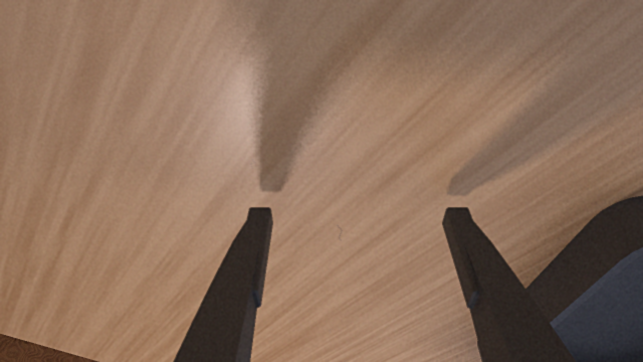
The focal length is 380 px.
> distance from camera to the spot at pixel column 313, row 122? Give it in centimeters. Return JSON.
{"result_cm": 12}
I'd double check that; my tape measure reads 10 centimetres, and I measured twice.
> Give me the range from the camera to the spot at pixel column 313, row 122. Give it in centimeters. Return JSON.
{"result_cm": 10}
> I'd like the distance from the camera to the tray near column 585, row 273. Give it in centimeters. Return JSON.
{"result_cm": 12}
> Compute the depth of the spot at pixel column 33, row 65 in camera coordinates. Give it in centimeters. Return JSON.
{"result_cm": 9}
